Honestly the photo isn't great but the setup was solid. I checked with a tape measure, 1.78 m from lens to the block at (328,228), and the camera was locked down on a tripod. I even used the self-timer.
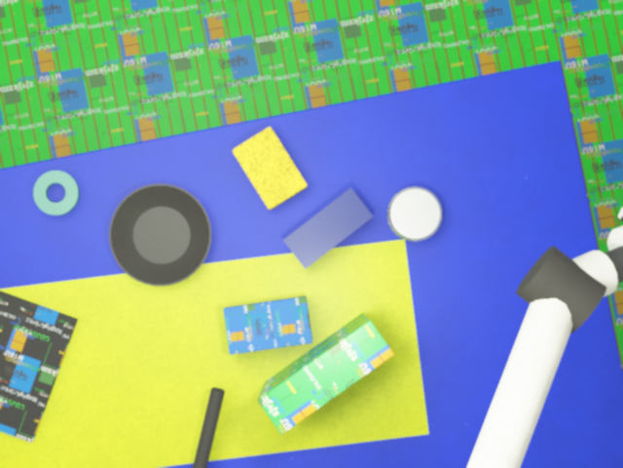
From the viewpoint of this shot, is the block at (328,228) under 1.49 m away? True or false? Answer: false
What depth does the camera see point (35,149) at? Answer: 2.57 m
